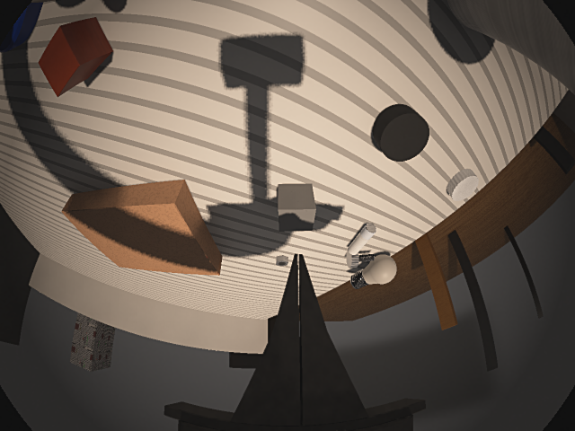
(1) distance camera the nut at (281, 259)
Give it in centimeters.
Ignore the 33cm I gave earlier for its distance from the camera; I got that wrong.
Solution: 26.9 centimeters.
